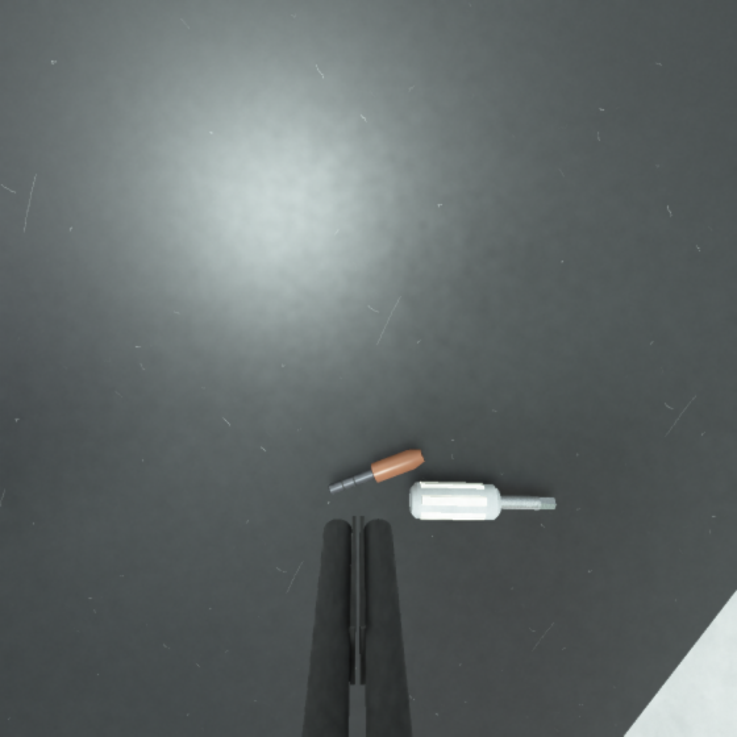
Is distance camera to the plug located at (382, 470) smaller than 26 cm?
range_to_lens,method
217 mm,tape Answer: Yes.
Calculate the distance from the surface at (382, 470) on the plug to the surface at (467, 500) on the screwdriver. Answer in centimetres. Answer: 4.1
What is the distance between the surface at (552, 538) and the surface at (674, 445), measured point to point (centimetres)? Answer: 7.5
